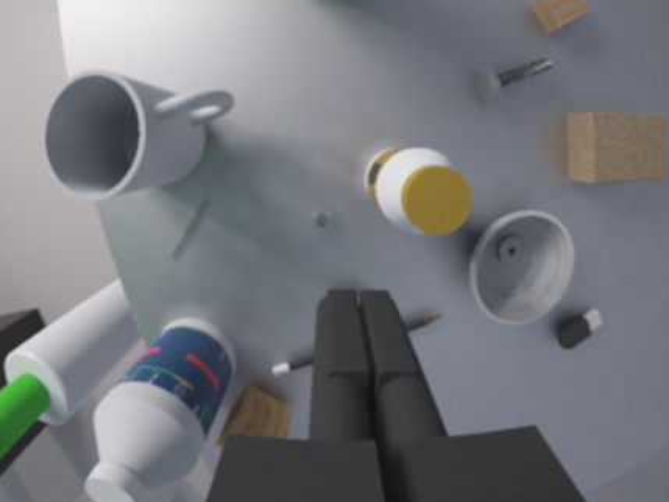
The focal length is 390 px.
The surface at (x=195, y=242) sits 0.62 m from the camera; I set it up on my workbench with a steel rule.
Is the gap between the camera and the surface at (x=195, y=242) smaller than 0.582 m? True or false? false
